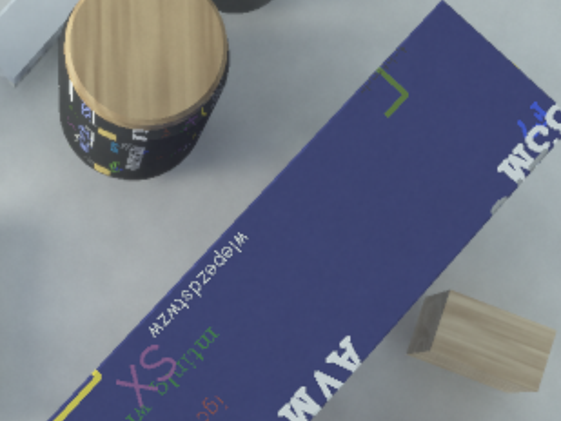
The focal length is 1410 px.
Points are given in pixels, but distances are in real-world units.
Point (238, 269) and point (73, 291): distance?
About 28.7 centimeters
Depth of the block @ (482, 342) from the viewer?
About 67.2 centimeters
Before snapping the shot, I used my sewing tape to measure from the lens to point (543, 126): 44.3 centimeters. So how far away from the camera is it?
44.3 centimeters
